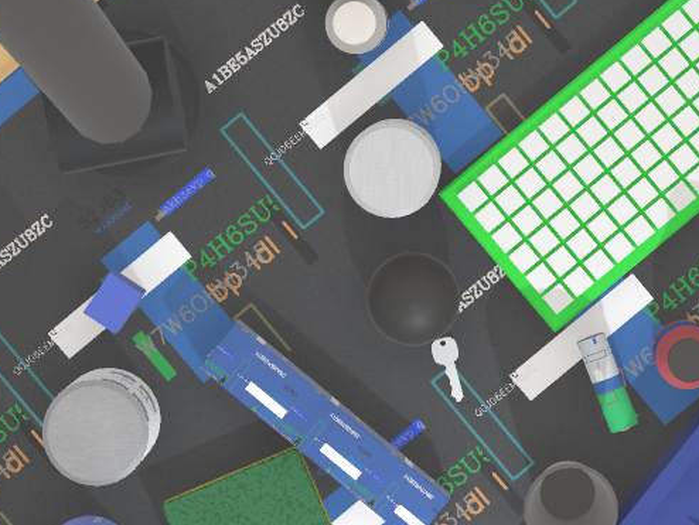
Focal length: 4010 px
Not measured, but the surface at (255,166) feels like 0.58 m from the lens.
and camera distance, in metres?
2.88 m

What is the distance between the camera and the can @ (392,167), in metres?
2.75 m

